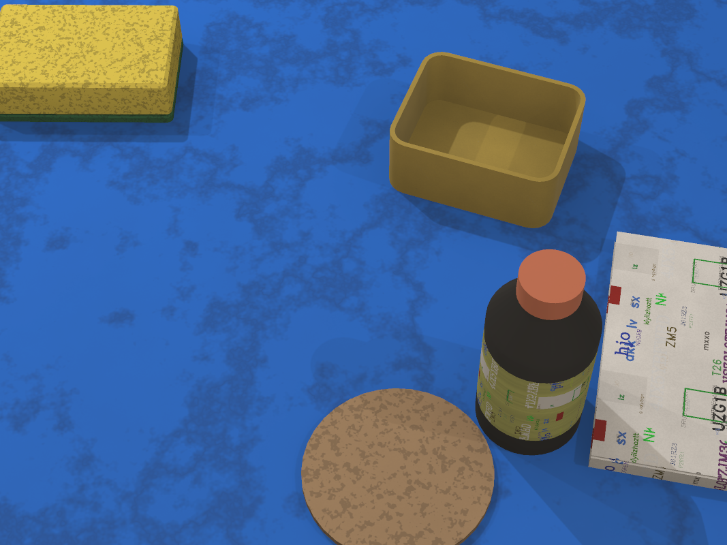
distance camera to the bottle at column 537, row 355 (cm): 60
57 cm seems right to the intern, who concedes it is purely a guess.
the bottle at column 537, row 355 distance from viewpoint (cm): 60
